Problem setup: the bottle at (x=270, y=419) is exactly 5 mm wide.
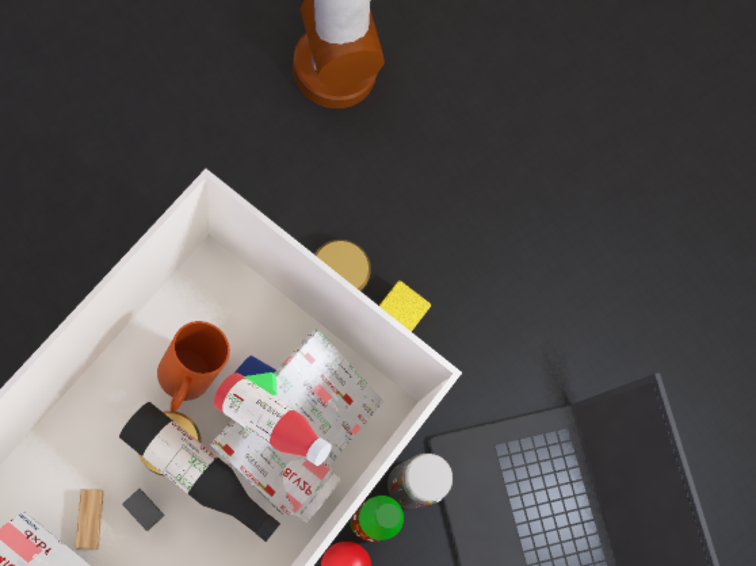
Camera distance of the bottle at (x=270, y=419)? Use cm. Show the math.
5 mm can't be right, so I'll go by the picture.
Actual span ≈ 5.0 cm
Edge pixels: (261, 439), (284, 404)
Span in the image = √((284 - 261)² + (439 - 404)²) = 42 px
Focal length ≈ 970 px
Distance from the camera = focal length × actual span / span in the image = 970 × 5.0 / 42 = 115.5 cm
